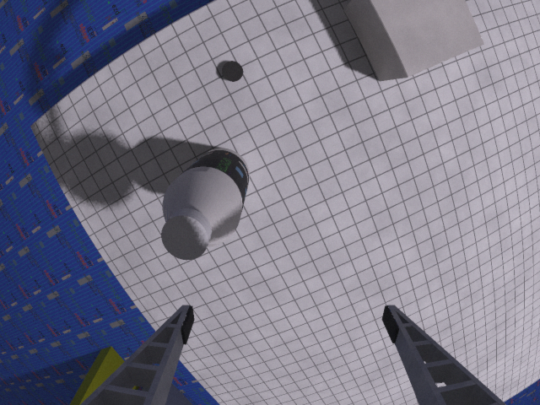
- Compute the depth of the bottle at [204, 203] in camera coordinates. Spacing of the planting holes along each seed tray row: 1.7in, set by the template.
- 8.4in
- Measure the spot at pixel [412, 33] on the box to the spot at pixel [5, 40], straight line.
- 64.2in
